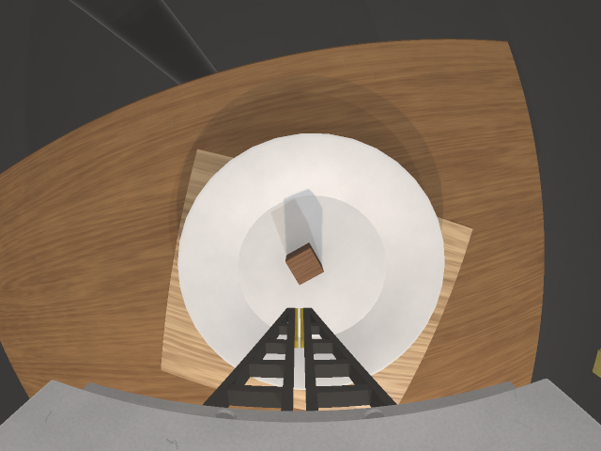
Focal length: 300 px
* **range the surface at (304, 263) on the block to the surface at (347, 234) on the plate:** 4.5 cm
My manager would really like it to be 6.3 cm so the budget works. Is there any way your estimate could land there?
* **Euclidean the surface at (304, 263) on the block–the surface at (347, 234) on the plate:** 4.5 cm
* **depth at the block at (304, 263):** 22.2 cm
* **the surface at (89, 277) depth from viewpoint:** 25 cm
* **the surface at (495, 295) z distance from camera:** 25.6 cm
